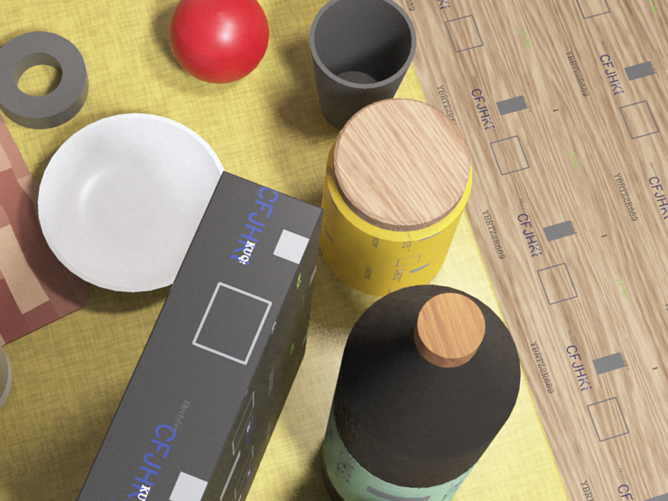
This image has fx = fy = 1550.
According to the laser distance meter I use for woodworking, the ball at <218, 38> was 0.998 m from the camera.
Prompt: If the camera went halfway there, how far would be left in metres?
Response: 0.499

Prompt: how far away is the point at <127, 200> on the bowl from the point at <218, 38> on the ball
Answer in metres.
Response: 0.122

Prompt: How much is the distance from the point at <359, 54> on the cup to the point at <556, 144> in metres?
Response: 1.085

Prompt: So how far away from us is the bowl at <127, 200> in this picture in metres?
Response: 1.018

